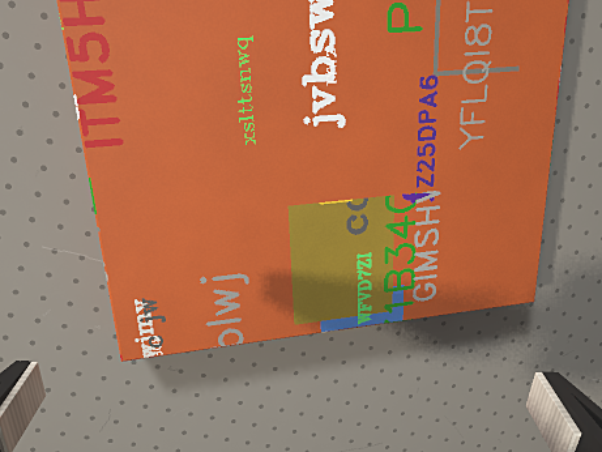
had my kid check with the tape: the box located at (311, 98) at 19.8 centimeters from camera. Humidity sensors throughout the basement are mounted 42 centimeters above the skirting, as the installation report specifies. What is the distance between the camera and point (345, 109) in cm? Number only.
20.2
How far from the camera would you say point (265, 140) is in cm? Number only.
19.9
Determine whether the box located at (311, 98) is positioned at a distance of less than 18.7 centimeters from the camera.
no
